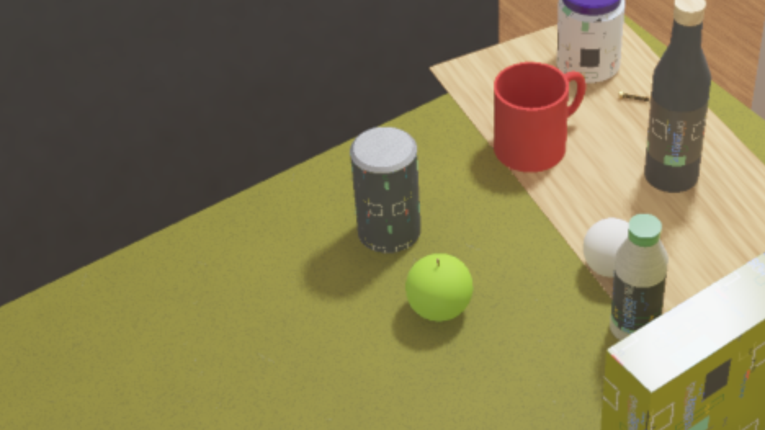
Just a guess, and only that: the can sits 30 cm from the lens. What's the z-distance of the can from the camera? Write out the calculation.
Physical span ≈ 6.3 cm
Opposite edges: (353, 193), (416, 187)
Span in pixels = √((416 - 353)² + (193 - 187)²) = 63 px
Focal length ≈ 1450 px
Distance = focal length · physical span / span in pixels = 1450 · 6.3 / 63 = 145.0 cm
